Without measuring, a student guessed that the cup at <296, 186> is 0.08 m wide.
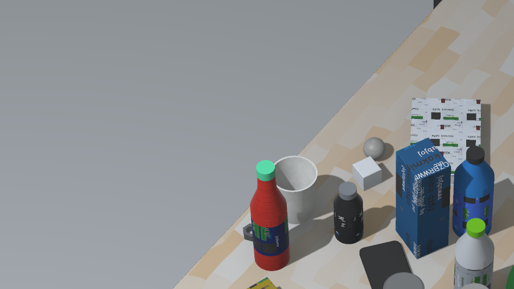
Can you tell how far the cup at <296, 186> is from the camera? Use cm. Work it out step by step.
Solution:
Actual size ≈ 5.9 cm
Edge pixels: (279, 191), (315, 188)
Size in pixels = √((315 − 279)² + (191 − 188)²) = 36 px
Focal length ≈ 1950 px
Distance from the camera = focal length × actual size / size in pixels = 1950 × 5.9 / 36 = 319.6 cm
